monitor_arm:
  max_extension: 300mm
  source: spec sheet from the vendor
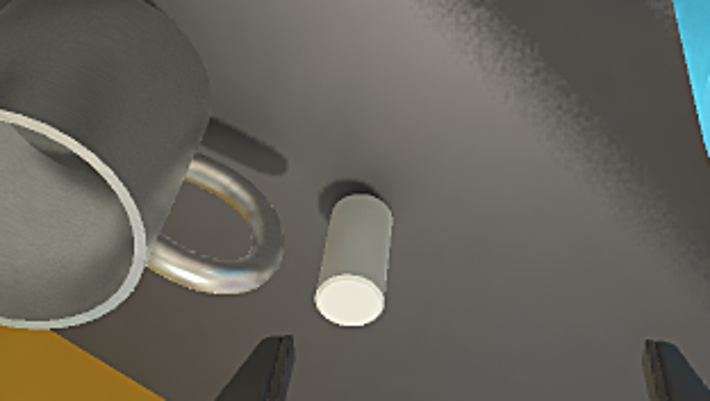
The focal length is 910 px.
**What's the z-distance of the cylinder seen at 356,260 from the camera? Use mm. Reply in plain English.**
The depth of the cylinder seen at 356,260 is 293mm.

